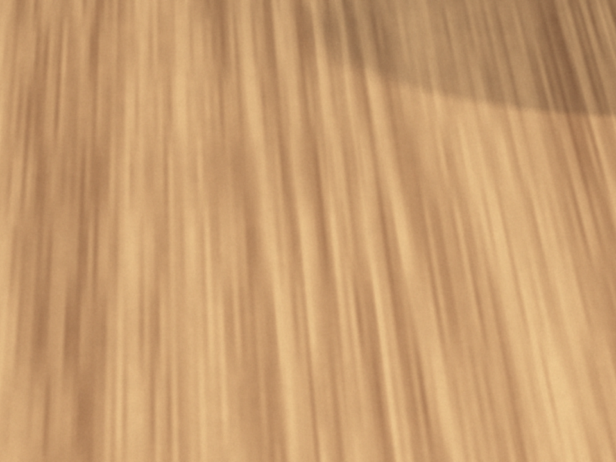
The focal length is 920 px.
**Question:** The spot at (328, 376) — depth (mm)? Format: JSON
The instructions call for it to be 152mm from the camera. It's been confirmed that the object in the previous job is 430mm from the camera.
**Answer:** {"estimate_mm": 169}

